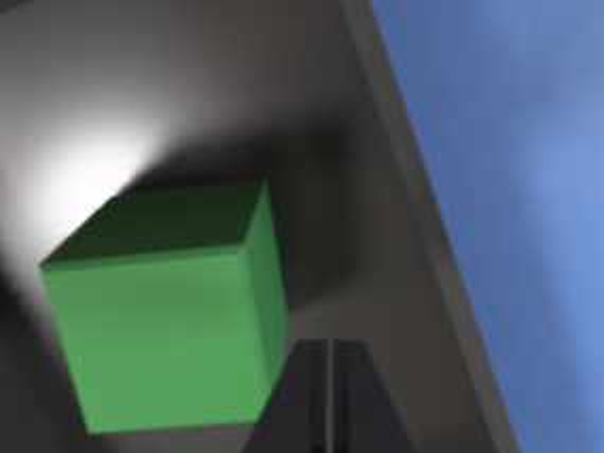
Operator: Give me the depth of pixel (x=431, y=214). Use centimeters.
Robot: 12.7 cm
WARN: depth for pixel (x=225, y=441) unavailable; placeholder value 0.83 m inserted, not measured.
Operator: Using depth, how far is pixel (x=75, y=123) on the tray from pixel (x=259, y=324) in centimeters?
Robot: 7.9 cm
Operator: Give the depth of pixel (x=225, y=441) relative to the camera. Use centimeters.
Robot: 20.2 cm
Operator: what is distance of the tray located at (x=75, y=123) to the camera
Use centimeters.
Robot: 15.9 cm
